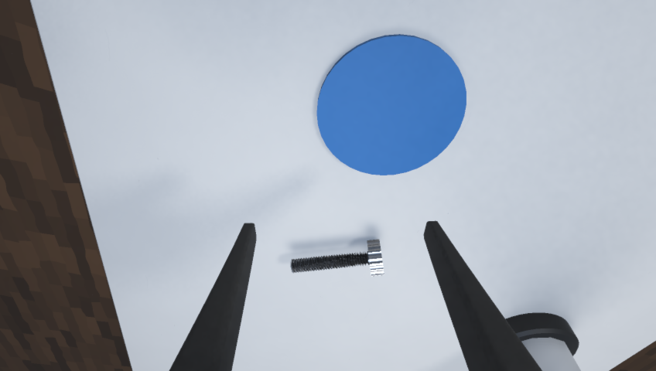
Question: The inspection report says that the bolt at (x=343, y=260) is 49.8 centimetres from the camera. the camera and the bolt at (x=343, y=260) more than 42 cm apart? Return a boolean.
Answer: true

